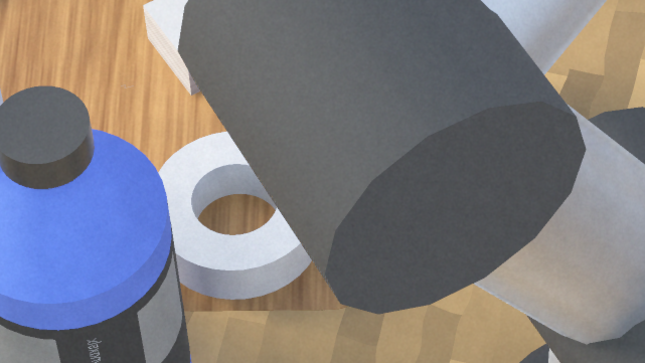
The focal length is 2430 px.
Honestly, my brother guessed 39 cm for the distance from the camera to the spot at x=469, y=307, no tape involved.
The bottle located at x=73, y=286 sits 75.7 cm from the camera.
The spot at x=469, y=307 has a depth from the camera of 87.9 cm.
